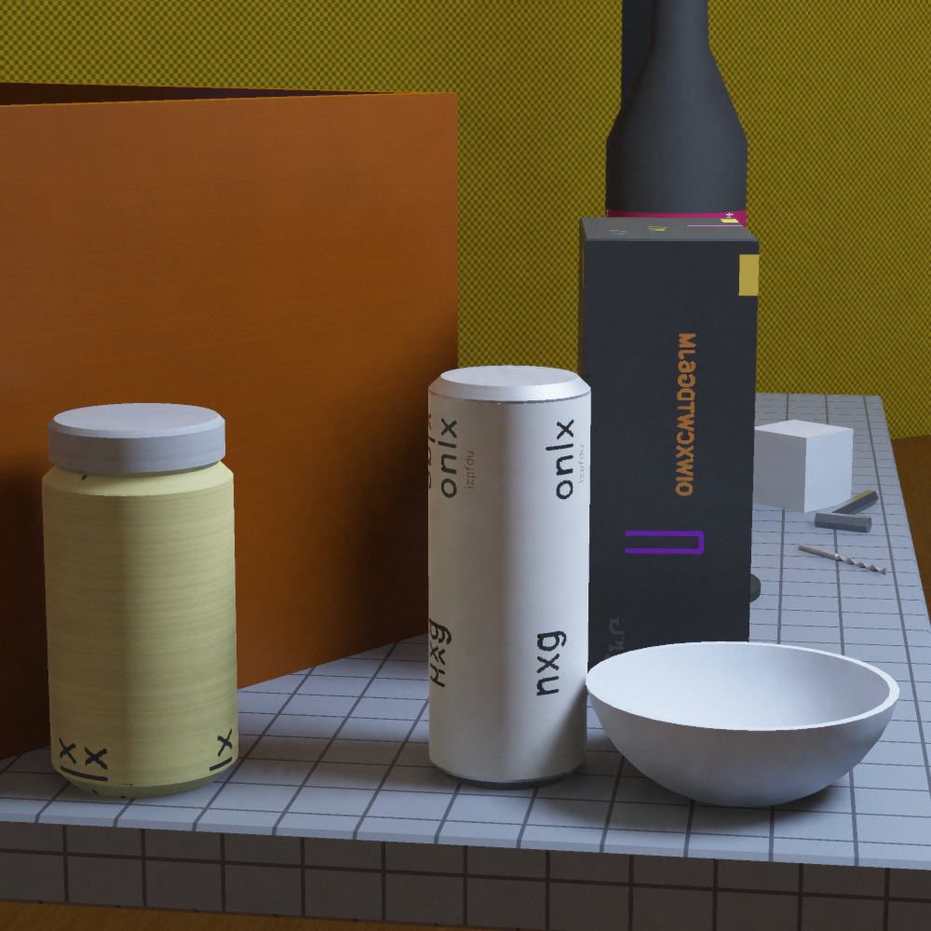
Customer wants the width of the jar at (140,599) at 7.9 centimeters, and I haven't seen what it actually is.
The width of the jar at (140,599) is 6.1 centimeters.
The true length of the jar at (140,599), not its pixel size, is 12.9 centimeters.
